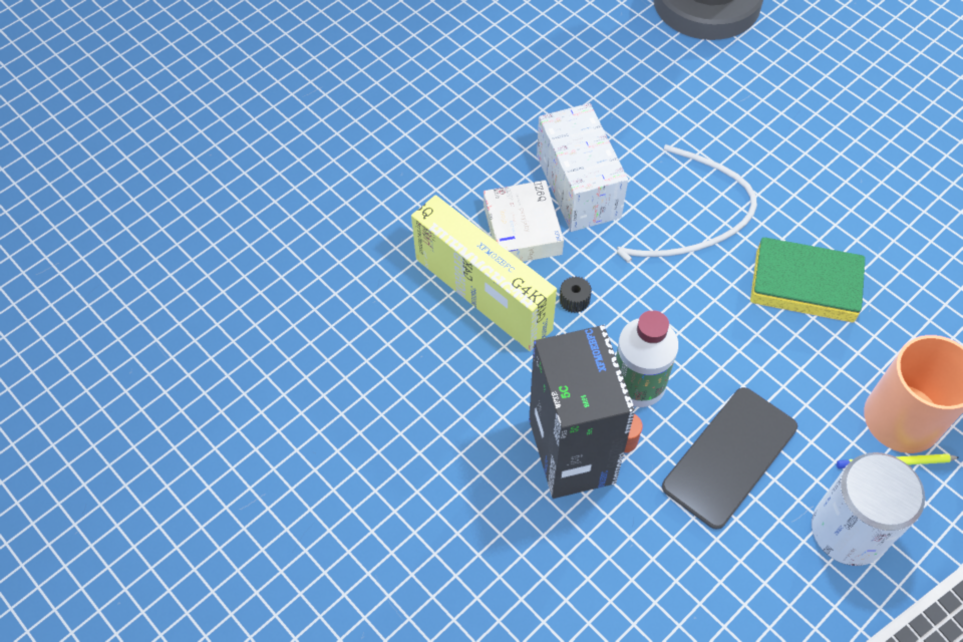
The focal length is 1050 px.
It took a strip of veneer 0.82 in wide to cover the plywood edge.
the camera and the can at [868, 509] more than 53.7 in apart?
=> No
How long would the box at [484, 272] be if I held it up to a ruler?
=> 7.6 in
